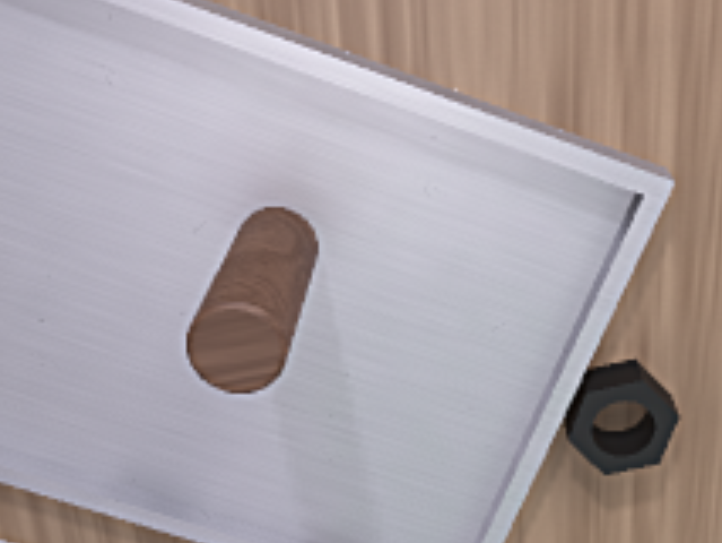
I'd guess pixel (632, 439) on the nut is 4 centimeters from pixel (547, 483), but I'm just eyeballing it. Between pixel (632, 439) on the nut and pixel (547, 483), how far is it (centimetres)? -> 2.9 cm
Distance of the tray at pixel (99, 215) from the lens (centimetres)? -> 29.1 cm
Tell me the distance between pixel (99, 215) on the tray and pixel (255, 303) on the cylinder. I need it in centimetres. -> 7.9 cm
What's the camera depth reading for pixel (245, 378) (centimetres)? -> 23.3 cm
